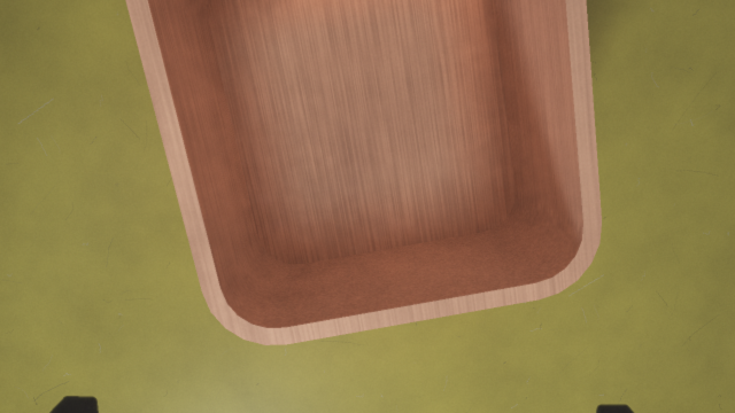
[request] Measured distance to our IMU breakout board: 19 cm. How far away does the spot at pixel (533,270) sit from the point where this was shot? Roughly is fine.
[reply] 22 cm.
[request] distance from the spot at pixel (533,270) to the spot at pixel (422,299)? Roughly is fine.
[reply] 5 cm.
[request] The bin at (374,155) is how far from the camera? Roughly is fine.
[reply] 28 cm.
